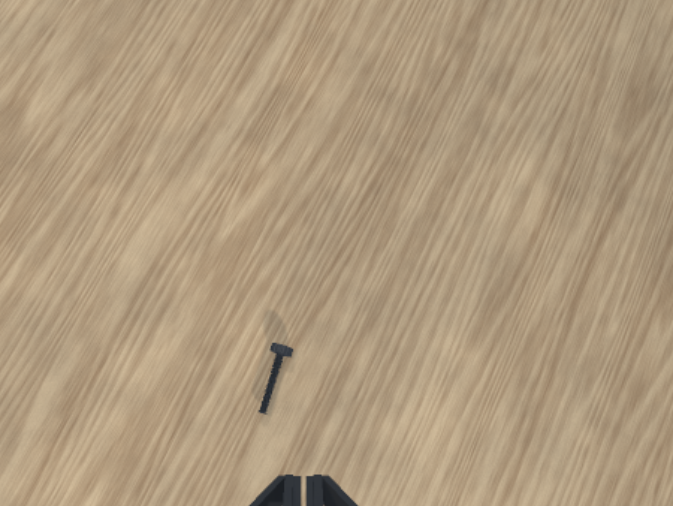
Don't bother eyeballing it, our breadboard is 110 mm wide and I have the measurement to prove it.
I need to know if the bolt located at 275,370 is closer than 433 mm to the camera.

yes

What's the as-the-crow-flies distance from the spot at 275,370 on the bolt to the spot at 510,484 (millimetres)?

142

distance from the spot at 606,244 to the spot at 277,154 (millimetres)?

204

